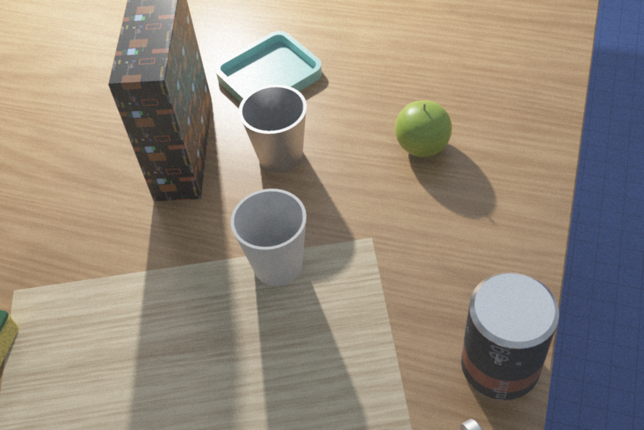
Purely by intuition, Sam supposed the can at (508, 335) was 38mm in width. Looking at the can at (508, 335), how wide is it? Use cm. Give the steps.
Depth ≈ 66.2 cm
Edge pixels: (466, 322), (548, 349)
Size in pixels = √((548 - 466)² + (349 - 322)²) = 86 px
Focal length ≈ 780 px
Actual size = depth · size in pixels / focal length = 66.2 · 86 / 780 = 7.3 cm
